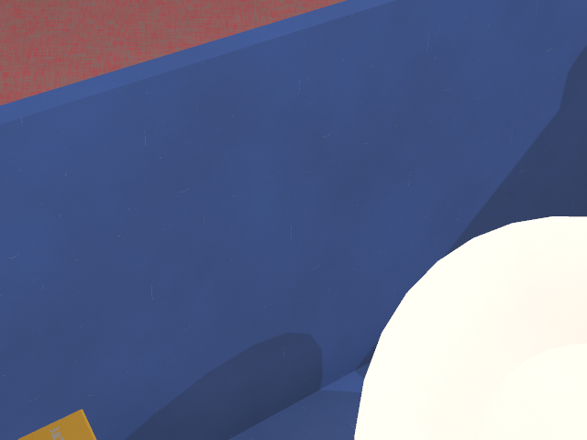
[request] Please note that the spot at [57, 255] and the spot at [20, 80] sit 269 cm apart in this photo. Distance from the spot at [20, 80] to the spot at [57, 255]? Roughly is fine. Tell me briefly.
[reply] Using the given value, 269 cm.
